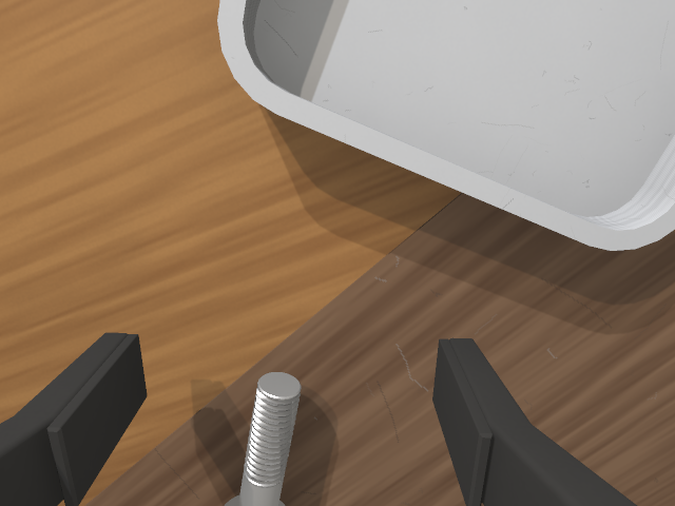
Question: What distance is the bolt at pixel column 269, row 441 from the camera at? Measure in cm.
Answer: 11.8

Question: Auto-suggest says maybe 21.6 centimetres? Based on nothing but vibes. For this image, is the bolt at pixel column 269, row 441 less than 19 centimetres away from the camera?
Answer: yes

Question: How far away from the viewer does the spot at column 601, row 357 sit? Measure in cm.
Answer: 13.1

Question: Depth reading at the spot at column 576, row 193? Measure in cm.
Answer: 11.2

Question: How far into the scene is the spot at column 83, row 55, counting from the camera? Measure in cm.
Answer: 10.5

